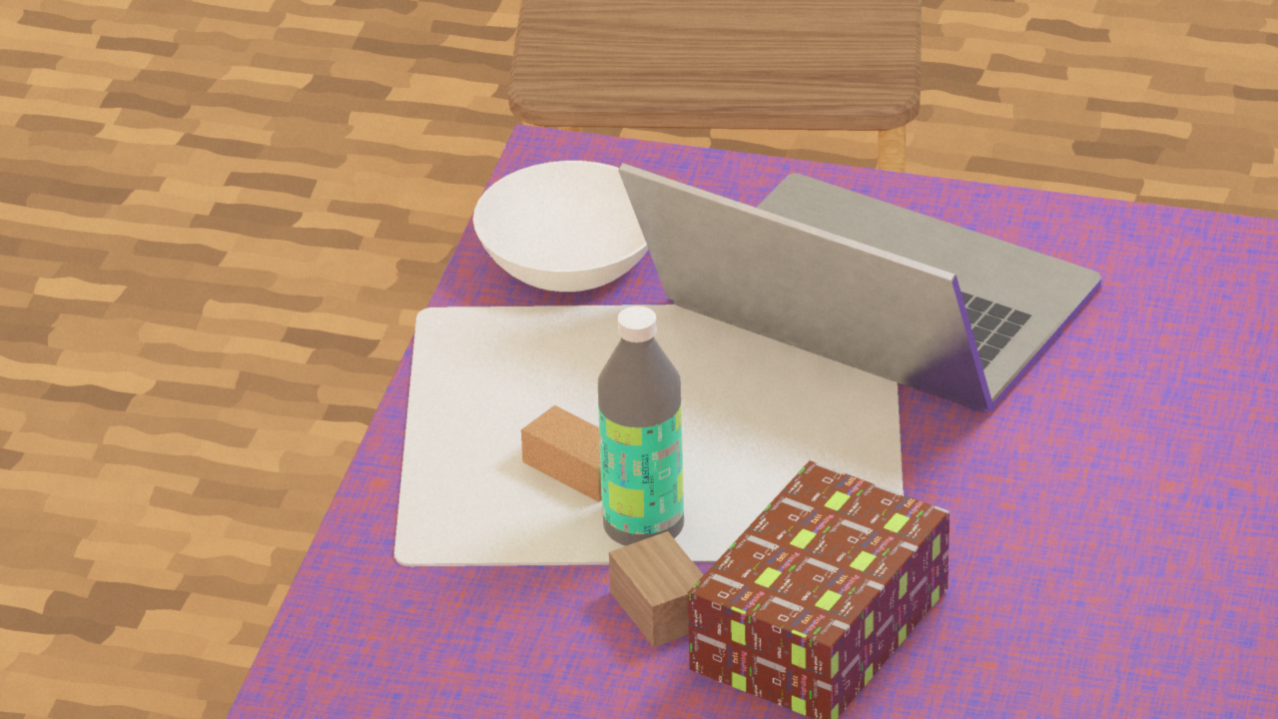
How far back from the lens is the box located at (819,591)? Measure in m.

3.3 m

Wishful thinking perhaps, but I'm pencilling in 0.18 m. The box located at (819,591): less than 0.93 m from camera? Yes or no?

no

